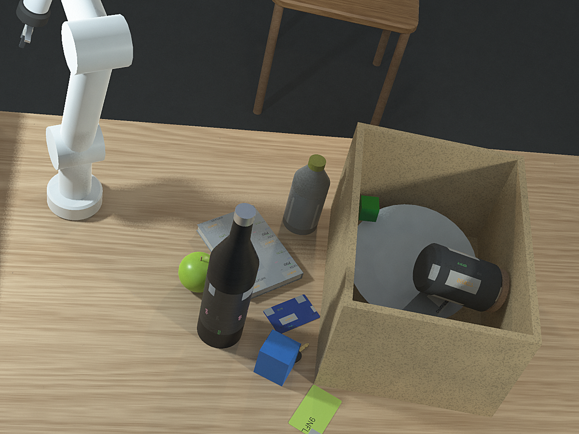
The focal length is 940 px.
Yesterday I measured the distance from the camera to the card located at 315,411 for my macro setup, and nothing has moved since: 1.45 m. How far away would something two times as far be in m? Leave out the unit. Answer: 2.9
